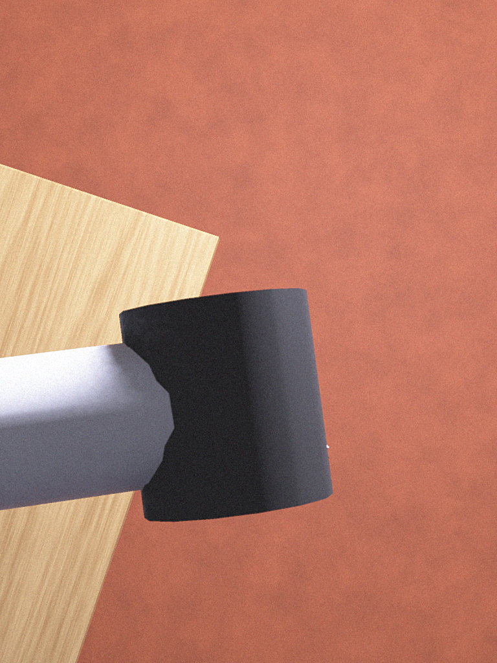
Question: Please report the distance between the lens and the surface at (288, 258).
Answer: 76.9in.

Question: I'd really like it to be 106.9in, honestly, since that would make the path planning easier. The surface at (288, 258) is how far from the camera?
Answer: 76.9in.

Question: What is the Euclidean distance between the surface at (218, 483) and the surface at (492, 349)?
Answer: 62.5in.

